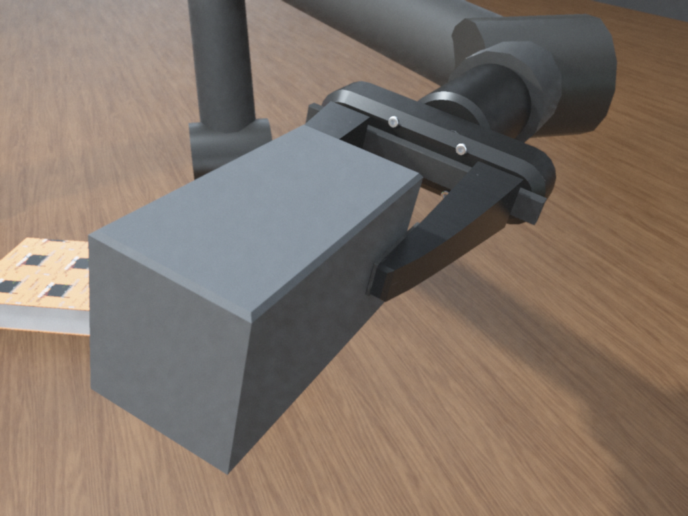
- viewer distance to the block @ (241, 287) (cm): 16.1
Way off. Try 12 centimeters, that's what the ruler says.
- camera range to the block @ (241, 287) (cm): 12
